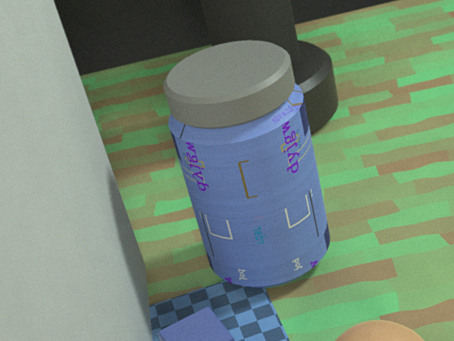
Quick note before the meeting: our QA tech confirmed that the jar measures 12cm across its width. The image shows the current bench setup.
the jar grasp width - 12cm
